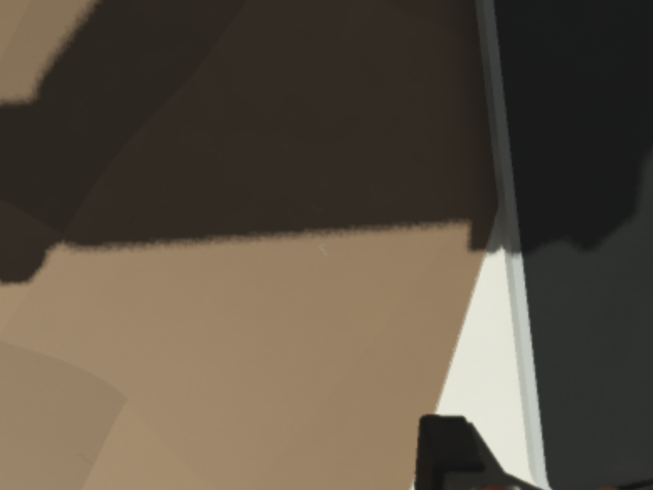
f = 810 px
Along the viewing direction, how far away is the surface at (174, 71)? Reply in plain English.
The surface at (174, 71) sits 19.4 cm from the camera.

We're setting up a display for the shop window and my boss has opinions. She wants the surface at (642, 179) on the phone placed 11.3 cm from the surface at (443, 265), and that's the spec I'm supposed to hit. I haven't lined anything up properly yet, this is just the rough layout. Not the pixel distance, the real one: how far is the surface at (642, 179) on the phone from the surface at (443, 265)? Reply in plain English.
Measured in 3D, the distance from the surface at (642, 179) on the phone to the surface at (443, 265) is 5.2 cm.

